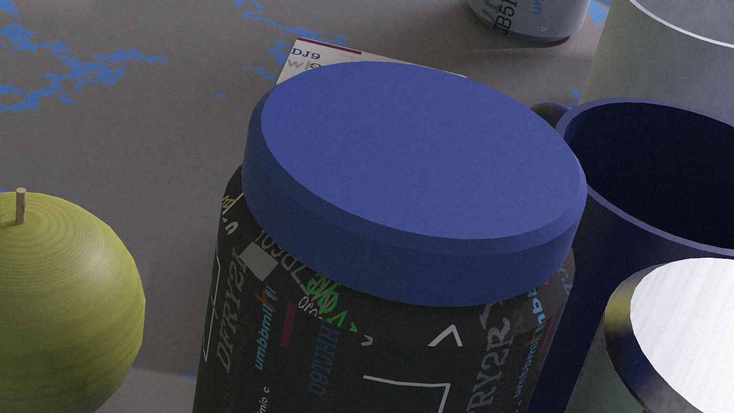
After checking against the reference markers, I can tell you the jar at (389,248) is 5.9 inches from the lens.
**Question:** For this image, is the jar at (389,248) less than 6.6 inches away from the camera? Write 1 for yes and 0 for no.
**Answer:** 1

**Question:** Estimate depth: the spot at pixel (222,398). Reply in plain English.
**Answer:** The depth is 7 inches.

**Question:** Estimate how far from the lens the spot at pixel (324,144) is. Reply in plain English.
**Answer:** 6.4 inches.

